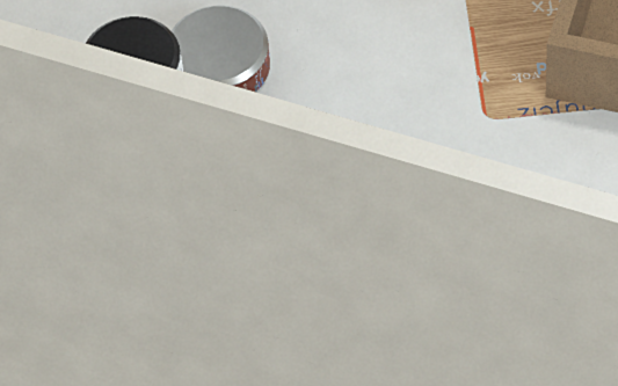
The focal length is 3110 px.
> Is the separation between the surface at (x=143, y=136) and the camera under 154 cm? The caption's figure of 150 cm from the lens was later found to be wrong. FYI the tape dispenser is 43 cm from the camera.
nope
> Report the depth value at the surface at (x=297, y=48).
Somewhere near 263 cm.
